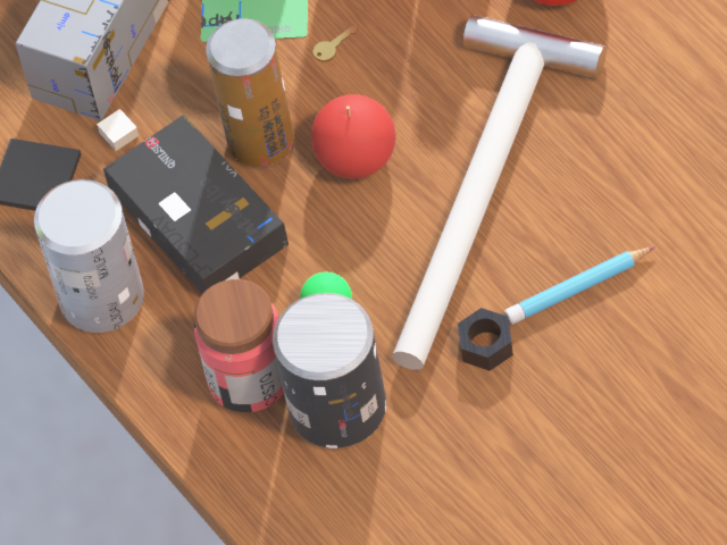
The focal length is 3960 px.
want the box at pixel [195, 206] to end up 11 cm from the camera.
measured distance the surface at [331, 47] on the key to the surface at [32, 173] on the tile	26 cm
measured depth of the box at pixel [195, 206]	305 cm
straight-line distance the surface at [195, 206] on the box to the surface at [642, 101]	36 cm
